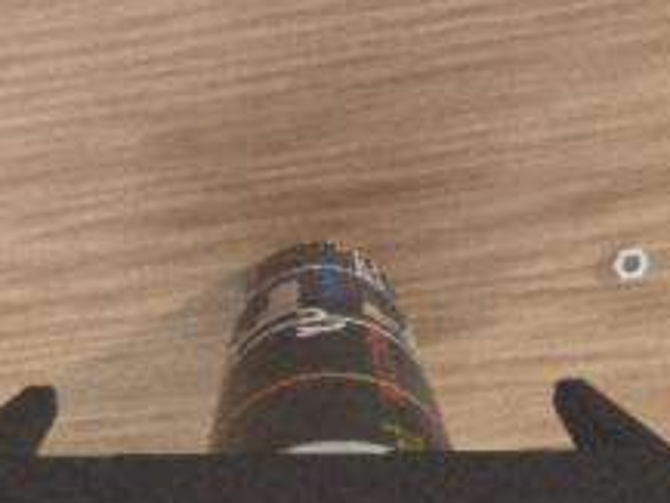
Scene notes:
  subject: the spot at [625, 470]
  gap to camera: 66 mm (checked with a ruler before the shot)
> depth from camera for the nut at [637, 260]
274 mm
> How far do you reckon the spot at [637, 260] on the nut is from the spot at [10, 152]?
213 mm
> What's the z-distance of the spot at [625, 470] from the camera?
66 mm
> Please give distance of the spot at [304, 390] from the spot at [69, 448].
163 mm
